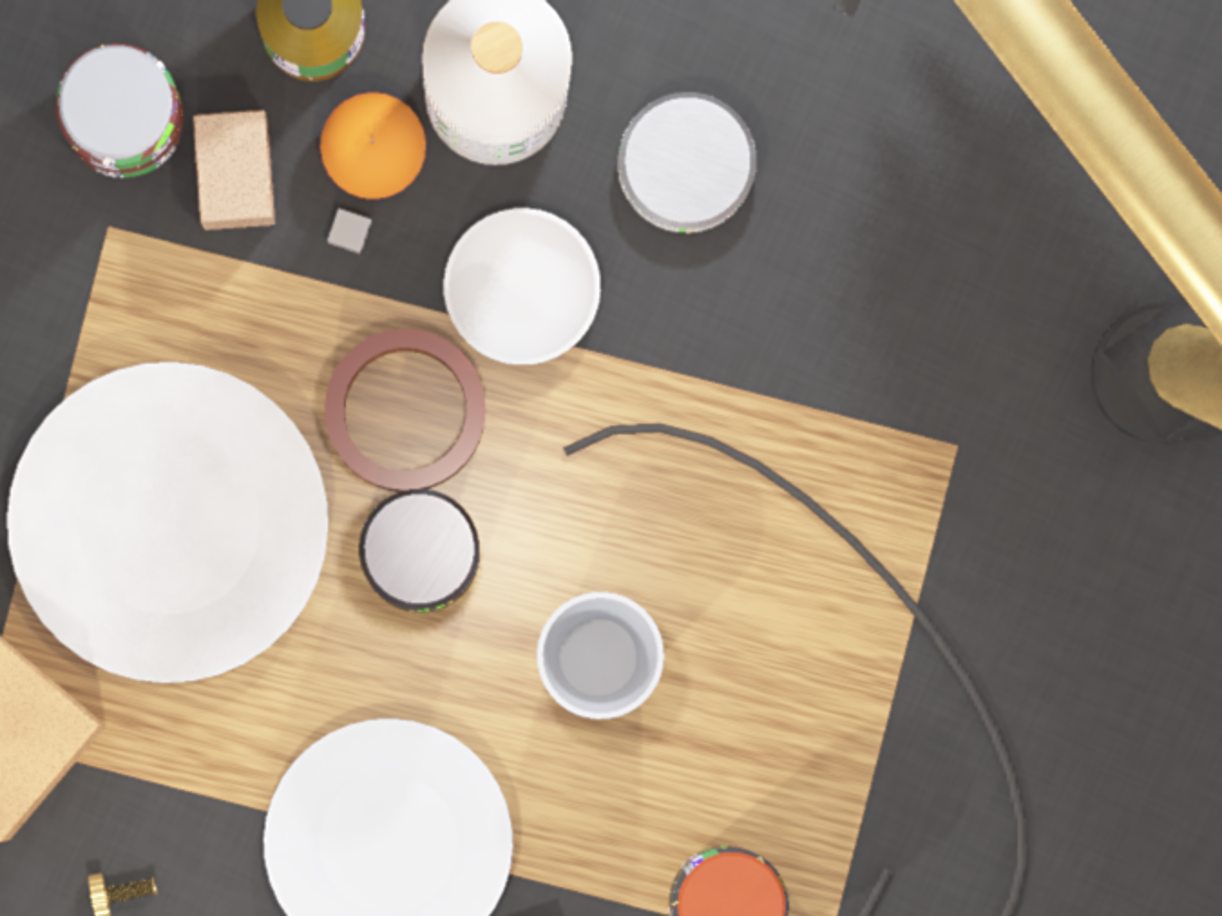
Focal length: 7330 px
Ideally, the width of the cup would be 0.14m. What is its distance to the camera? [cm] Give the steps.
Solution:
Actual size ≈ 7.6 cm
Edges: (538, 655), (661, 655)
Size in pixels = 661 - 538 = 123 px
Distance from the camera = focal length × actual size / size in pixels = 7330 × 7.6 / 123 = 452.9 cm
